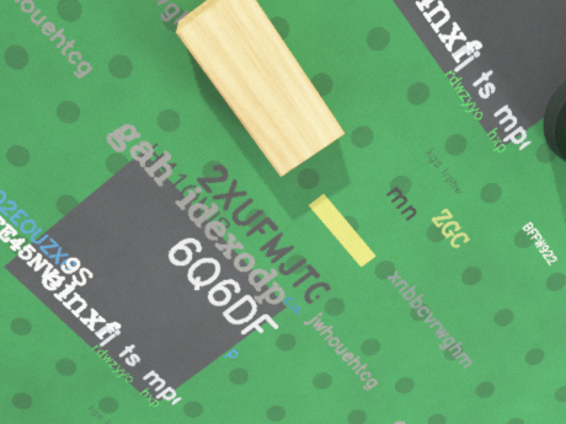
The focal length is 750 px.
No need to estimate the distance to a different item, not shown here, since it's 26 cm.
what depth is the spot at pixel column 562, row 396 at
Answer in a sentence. The depth at the spot at pixel column 562, row 396 is 47.8 cm.
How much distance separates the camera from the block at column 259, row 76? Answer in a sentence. The block at column 259, row 76 sits 34.5 cm from the camera.
